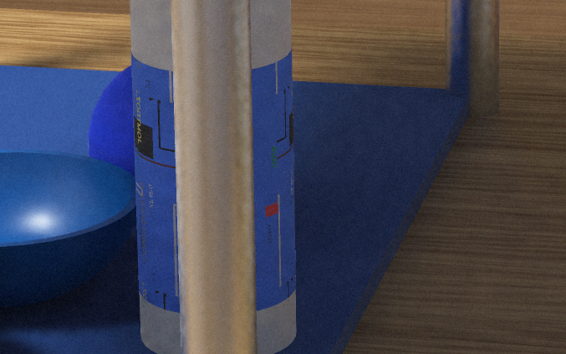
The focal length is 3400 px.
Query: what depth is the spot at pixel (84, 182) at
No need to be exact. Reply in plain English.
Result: It's about 107 cm away.
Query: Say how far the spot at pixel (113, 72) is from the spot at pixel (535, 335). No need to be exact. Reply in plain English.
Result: It comes to 28 cm.
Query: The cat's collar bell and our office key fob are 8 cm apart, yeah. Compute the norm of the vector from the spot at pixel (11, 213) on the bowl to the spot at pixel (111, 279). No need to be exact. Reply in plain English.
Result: Estimated: 5 cm.
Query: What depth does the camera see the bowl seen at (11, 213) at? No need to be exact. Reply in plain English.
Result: Around 108 cm.
